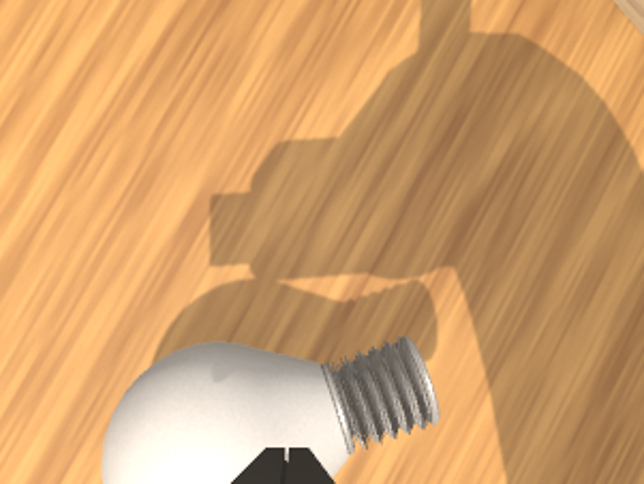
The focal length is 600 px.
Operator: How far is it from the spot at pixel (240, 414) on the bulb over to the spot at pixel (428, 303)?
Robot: about 80 mm
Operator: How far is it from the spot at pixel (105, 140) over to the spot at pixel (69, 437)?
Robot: about 92 mm
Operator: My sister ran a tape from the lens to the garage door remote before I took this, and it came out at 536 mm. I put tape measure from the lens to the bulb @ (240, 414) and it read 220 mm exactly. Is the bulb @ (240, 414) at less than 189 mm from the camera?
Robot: nope
